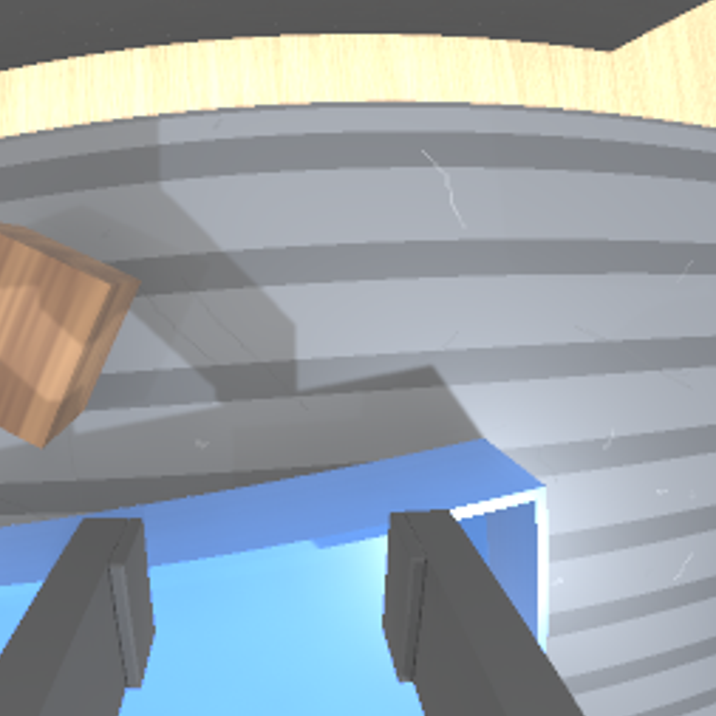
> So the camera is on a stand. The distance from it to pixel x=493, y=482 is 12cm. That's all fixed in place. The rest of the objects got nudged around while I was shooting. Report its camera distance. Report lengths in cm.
12
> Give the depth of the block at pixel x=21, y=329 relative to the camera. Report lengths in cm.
9.7
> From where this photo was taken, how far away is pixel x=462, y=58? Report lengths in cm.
79.8
